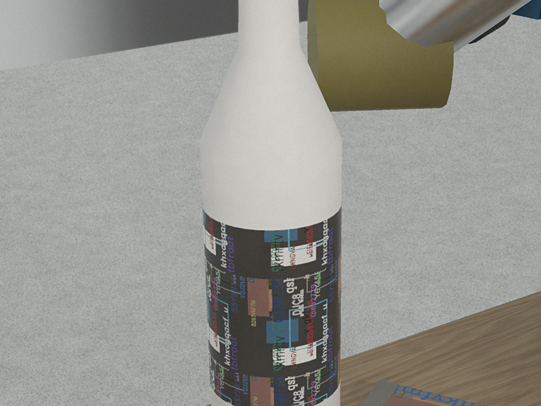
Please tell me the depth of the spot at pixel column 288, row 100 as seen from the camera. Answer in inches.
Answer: 22.1 inches
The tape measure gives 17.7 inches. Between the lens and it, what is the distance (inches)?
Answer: 17.7 inches
